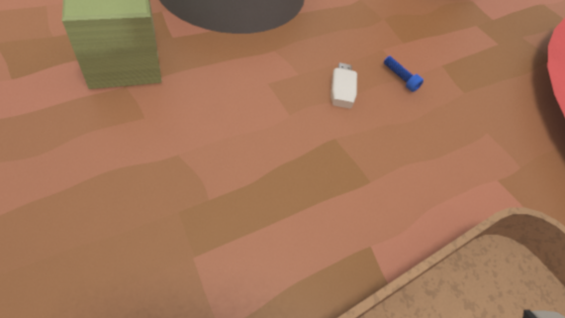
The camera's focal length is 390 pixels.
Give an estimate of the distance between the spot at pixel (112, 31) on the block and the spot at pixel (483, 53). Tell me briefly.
~0.218 metres

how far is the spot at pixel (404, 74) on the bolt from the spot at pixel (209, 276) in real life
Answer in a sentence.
That's roughly 0.15 metres.

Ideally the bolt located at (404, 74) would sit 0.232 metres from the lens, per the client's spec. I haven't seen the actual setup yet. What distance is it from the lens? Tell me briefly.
Somewhere near 0.218 metres.

